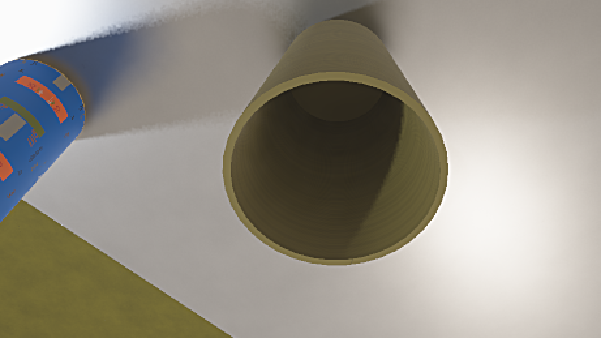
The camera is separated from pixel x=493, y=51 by 285 millimetres.
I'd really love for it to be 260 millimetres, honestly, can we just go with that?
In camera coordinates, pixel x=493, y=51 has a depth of 285 millimetres.
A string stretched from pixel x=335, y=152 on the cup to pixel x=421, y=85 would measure 62 millimetres.
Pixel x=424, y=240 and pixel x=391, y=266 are 30 millimetres apart.
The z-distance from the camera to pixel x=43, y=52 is 303 millimetres.
